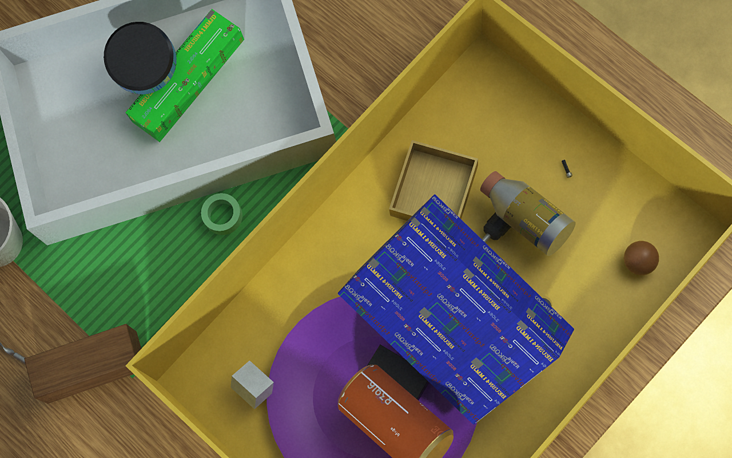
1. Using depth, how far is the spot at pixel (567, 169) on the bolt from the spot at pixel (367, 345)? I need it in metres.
0.32 m
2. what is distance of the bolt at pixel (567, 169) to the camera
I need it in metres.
1.5 m
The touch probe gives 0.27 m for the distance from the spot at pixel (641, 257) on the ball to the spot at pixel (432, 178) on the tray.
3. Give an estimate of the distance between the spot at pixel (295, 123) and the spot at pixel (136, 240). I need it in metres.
0.25 m
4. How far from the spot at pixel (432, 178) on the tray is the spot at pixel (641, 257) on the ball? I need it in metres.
0.27 m
